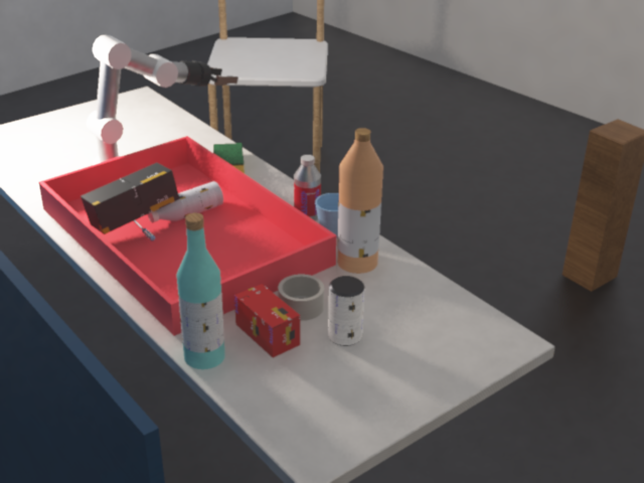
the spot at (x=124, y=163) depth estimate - 7.2 feet
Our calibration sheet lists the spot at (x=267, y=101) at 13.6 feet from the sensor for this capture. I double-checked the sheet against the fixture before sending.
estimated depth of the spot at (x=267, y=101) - 13.6 feet
